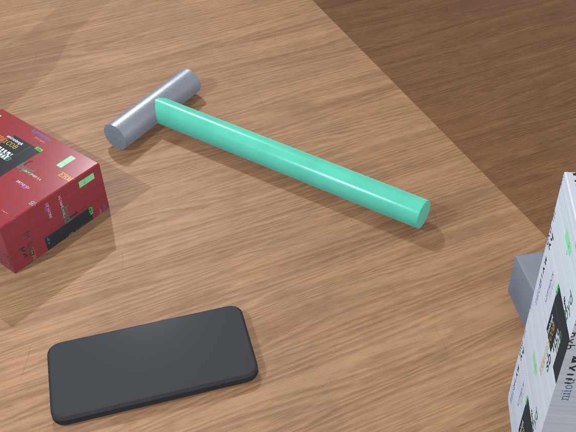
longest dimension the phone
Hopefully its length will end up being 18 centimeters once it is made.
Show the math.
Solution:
Distance: about 57.9 cm
Edge pixels: (49, 387), (250, 339)
Span in pixels = sqrt((250 - 49)^2 + (387 - 339)^2) = 207 px
Focal length: about 830 px
Physical span = distance * span in pixels / focal length = 57.9 * 207 / 830 = 14.4 cm
